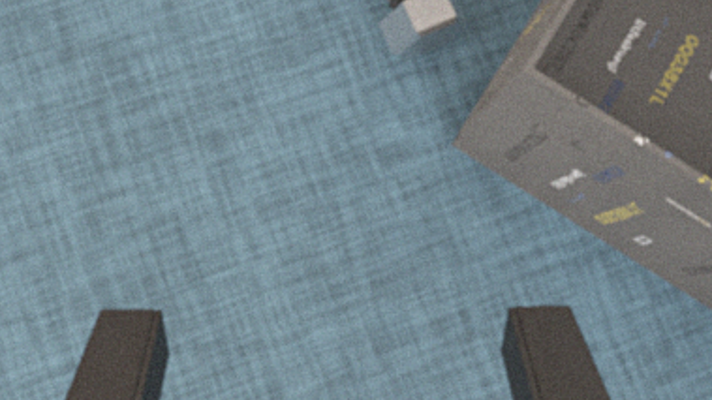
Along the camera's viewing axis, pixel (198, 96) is 280 millimetres out.
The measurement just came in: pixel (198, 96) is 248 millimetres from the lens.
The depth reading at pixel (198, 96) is 248 millimetres.
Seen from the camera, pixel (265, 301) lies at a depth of 240 millimetres.
